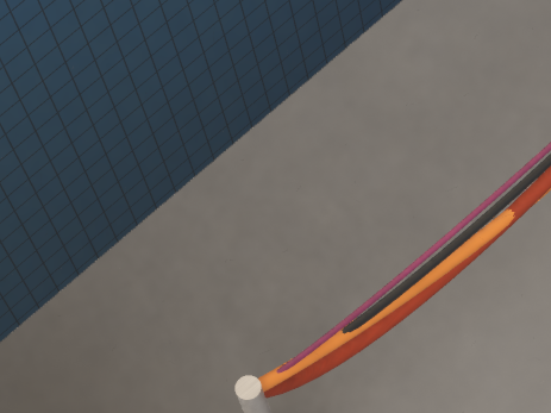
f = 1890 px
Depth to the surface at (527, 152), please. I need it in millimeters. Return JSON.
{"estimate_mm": 1257}
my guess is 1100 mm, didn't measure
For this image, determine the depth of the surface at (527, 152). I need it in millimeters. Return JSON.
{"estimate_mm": 1257}
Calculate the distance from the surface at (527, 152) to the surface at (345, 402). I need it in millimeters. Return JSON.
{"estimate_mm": 211}
